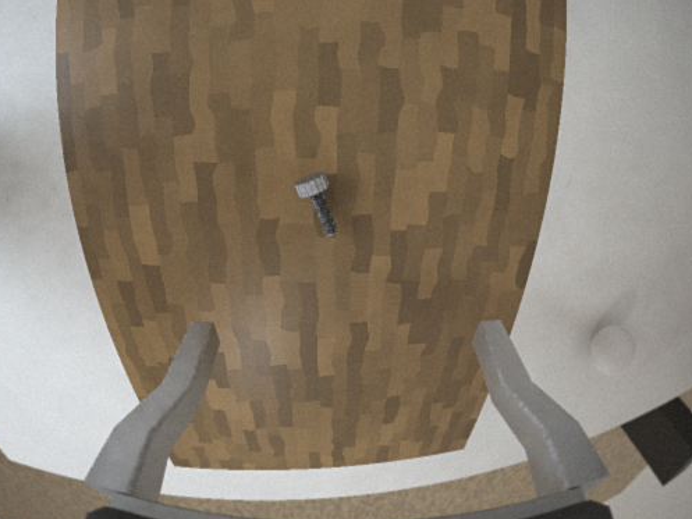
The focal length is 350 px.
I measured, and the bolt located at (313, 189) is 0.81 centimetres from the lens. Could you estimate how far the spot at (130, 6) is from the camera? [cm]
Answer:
10.7 centimetres from the camera.
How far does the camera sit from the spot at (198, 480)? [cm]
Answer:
Around 25.5 centimetres.
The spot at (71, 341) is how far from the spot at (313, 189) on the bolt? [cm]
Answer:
My estimate is 18.7 centimetres.
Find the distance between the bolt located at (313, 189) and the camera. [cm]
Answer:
That 0.81 centimetres doesn't fit this picture. I'd estimate 14.4 centimetres.
